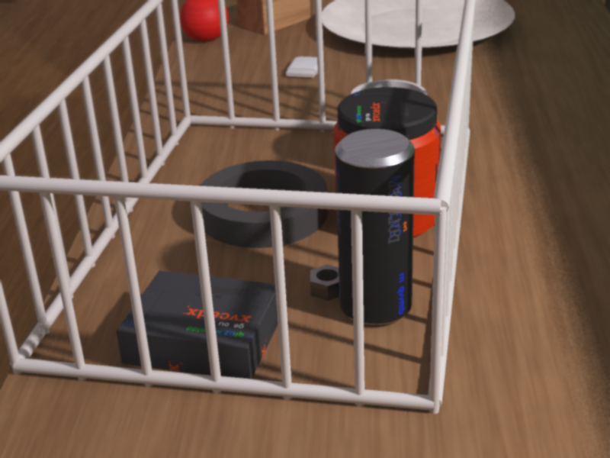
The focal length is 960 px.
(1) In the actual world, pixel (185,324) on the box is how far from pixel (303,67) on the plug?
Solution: 21 inches.
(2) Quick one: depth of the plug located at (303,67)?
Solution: 44 inches.
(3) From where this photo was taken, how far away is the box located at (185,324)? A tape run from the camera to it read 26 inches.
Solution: 26 inches.
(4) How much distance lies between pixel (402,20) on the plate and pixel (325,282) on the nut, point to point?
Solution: 25 inches.
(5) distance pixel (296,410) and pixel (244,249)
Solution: 8 inches.
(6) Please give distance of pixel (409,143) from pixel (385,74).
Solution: 19 inches.
